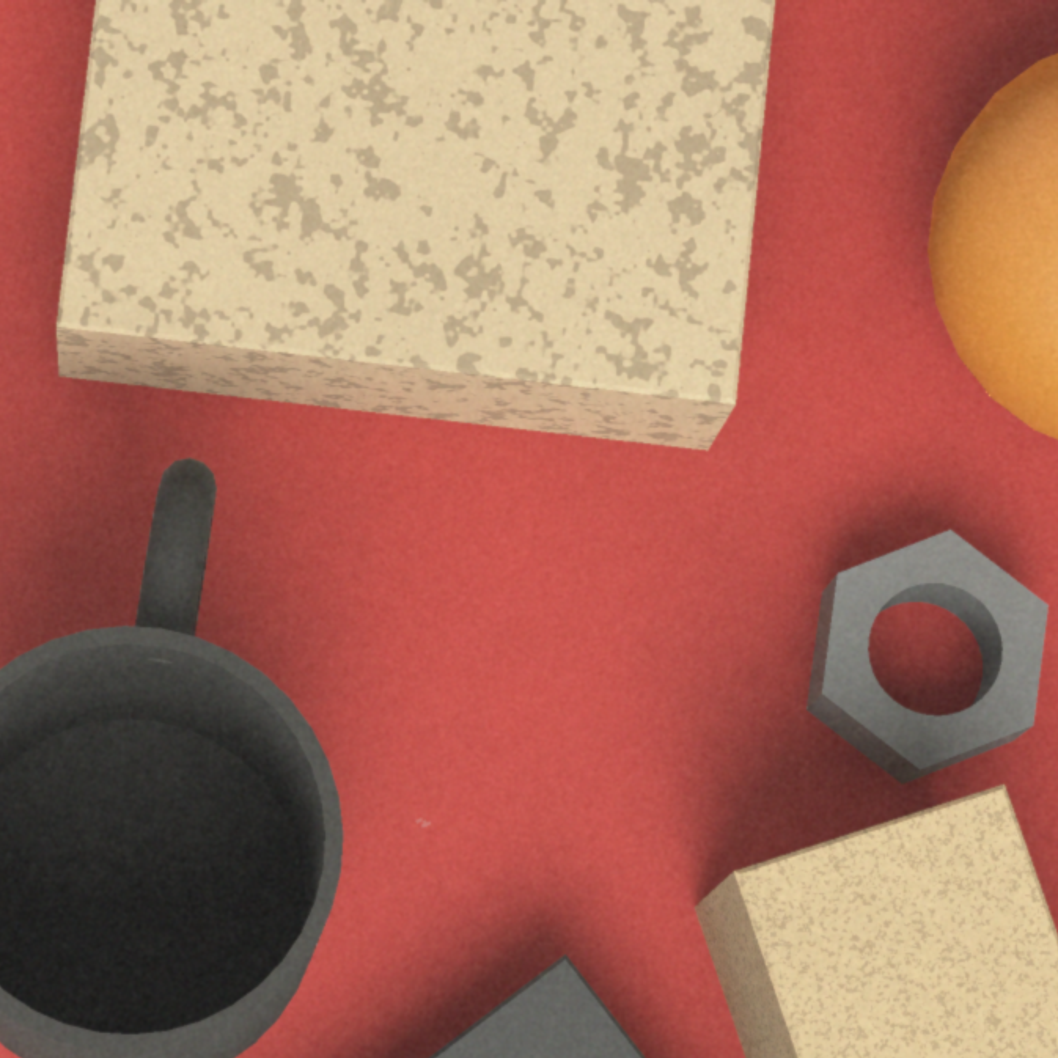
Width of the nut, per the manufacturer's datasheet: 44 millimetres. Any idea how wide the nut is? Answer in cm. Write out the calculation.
Actual size ≈ 4.4 cm (from the question)
So the width is 4.4 cm.
